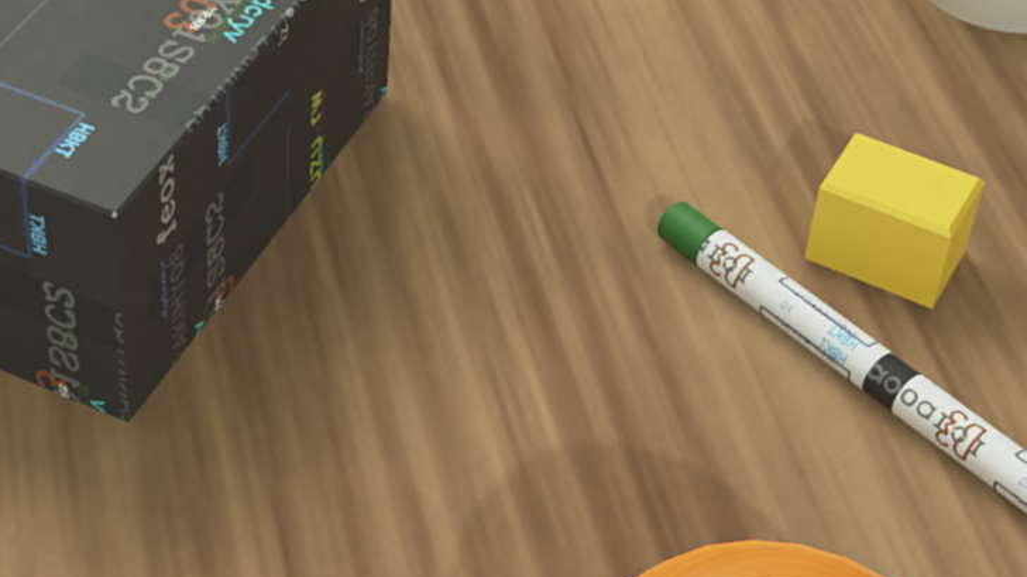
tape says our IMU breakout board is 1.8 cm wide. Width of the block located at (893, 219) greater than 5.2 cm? Nope
